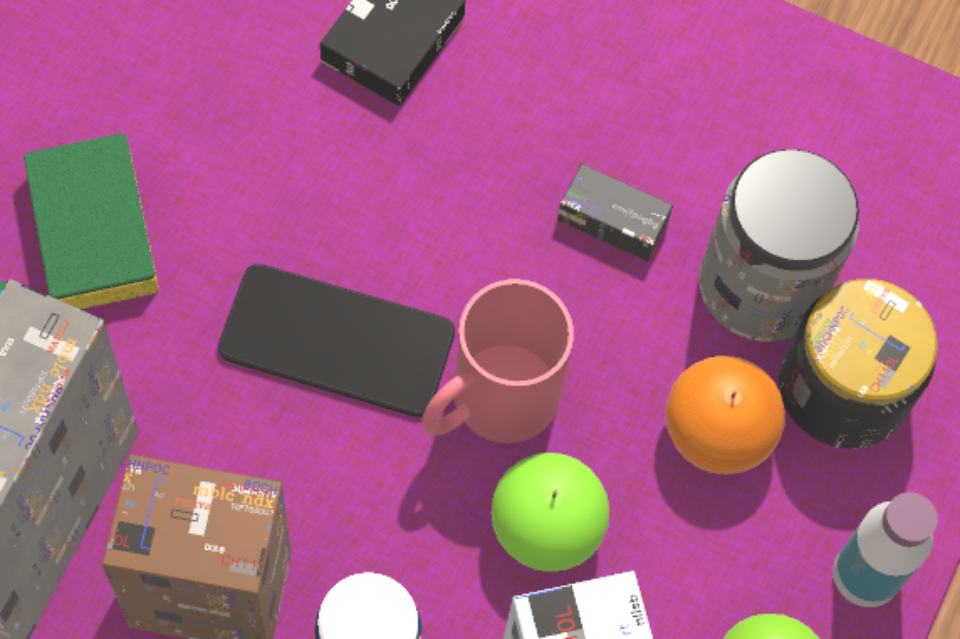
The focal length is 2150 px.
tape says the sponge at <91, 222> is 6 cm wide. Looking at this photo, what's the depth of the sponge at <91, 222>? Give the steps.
Real size = 6.0 cm (as stated)
Edges: (38, 234), (141, 212)
Size in the image = sqrt((141 - 38)**2 + (234 - 212)**2) = 105 px
Distance from the camera = focal length * real size / size in the image = 2150 * 6.0 / 105 = 122.9 cm
